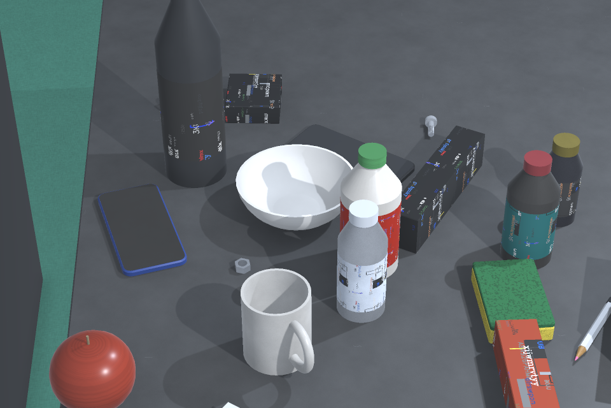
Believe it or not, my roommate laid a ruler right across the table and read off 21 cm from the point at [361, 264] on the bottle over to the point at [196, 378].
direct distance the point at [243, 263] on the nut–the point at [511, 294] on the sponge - 31 cm
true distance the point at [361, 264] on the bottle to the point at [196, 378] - 21 cm
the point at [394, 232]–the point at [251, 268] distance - 17 cm
